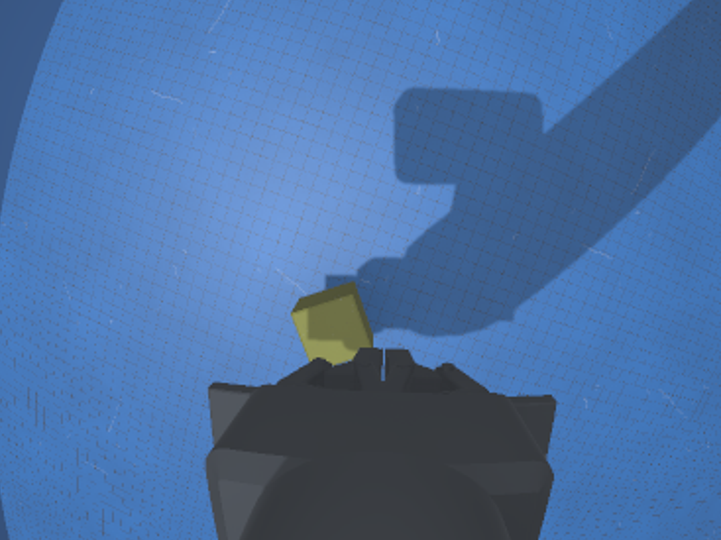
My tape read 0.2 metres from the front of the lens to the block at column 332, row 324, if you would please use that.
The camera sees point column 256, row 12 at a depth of 0.201 metres.
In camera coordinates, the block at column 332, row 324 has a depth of 0.2 metres.
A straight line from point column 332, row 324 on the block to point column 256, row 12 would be 0.163 metres long.
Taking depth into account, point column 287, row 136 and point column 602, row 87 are 0.172 metres apart.
